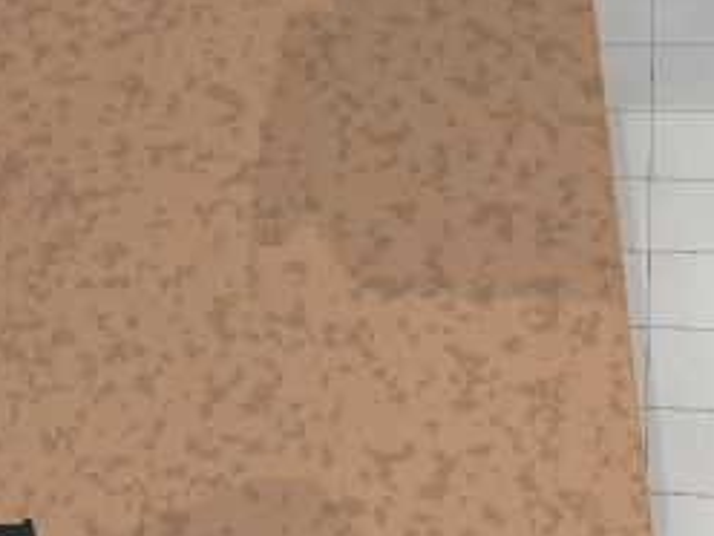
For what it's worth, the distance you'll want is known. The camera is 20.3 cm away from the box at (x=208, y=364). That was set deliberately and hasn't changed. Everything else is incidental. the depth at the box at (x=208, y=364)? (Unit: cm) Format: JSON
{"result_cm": 20.3}
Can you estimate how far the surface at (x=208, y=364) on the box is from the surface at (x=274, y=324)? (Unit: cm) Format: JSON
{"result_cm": 1.7}
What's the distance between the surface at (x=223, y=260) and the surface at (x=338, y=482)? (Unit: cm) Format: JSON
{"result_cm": 5.9}
